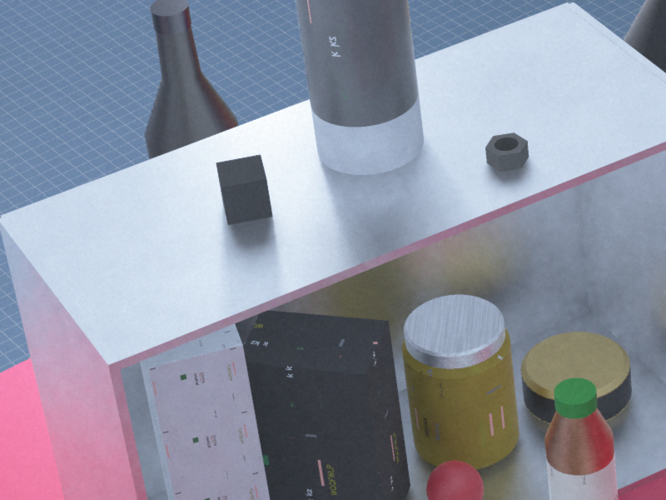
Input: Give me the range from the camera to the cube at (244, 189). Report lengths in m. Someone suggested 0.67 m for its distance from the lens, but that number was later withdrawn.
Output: 1.74 m.
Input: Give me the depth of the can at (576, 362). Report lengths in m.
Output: 2 m.
